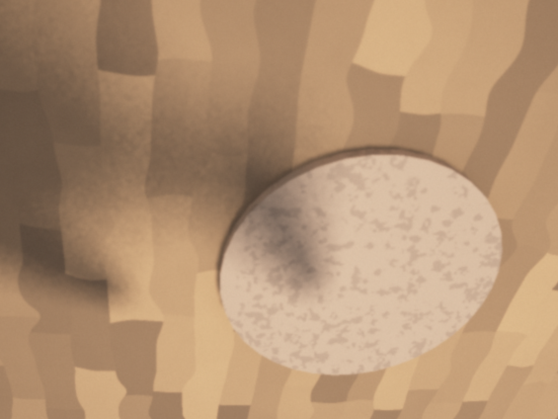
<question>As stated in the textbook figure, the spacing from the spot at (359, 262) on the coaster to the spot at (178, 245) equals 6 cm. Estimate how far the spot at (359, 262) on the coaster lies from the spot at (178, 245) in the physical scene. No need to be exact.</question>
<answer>6 cm</answer>
